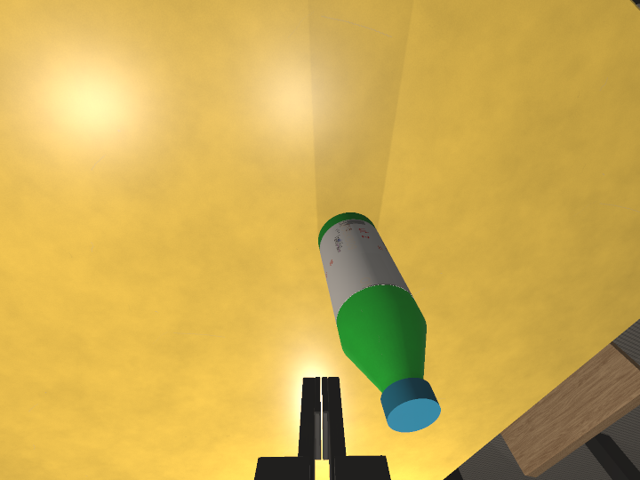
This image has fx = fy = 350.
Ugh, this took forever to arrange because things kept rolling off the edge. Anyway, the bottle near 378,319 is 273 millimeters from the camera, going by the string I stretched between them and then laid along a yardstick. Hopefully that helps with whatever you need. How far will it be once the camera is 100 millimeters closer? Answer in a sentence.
That comes to 173 millimeters.
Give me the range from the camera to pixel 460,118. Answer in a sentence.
The depth of pixel 460,118 is 381 millimeters.
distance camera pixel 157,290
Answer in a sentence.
Seen from the camera, pixel 157,290 lies at a depth of 446 millimeters.
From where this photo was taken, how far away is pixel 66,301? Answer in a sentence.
In camera coordinates, pixel 66,301 has a depth of 438 millimeters.
